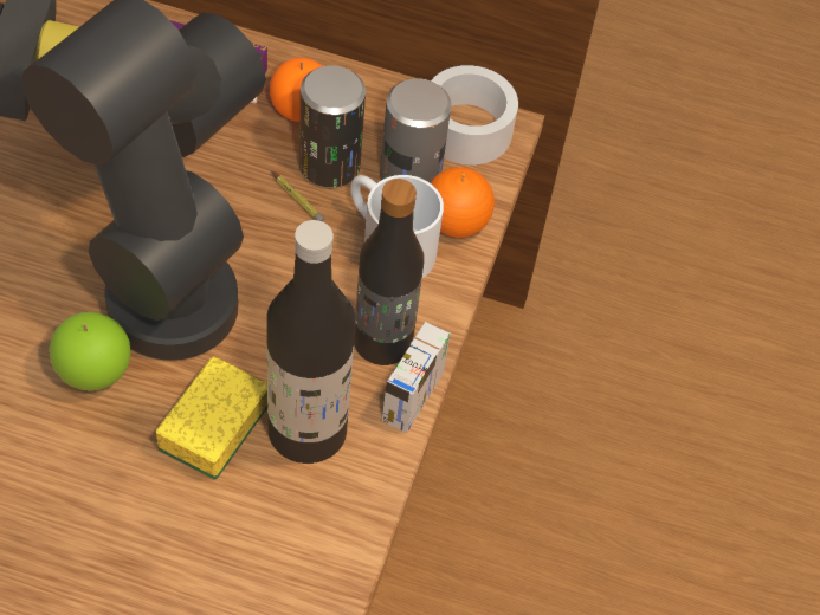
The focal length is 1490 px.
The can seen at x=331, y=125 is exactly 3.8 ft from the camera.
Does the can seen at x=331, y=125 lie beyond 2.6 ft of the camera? Yep.
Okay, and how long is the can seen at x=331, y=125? 0.3 ft.
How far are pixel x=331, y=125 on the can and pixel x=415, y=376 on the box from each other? 0.7 ft.
